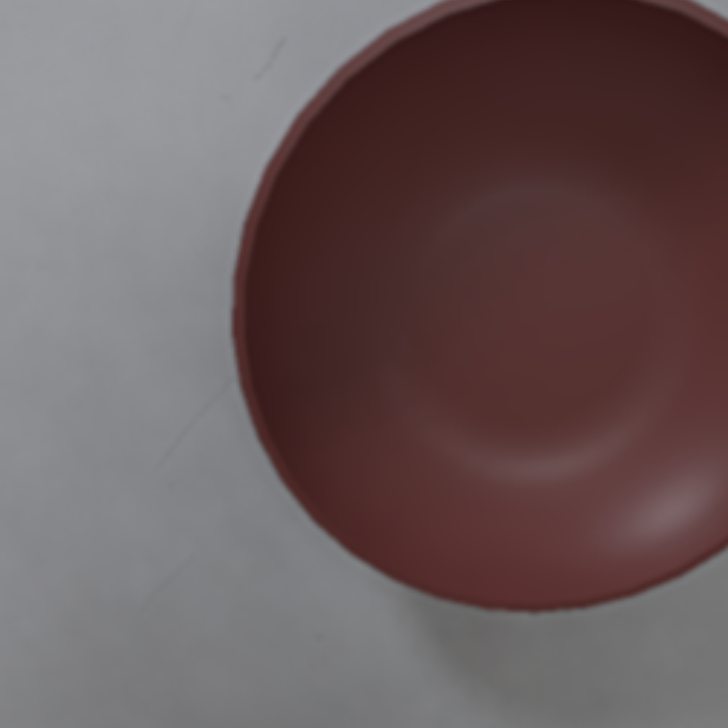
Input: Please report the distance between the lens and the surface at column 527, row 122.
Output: Depth: 25.5 centimeters.
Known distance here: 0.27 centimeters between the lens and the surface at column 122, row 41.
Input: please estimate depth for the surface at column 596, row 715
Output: It's roughly 30.2 centimeters from the lens.
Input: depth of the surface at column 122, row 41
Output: About 25.9 centimeters, going by the photo. Is 0.27 centimeters a typo?
